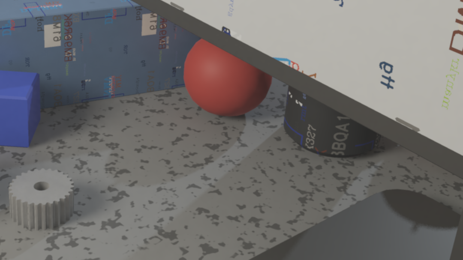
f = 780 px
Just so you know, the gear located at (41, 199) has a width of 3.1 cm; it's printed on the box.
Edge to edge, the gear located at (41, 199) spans 3.1 cm.
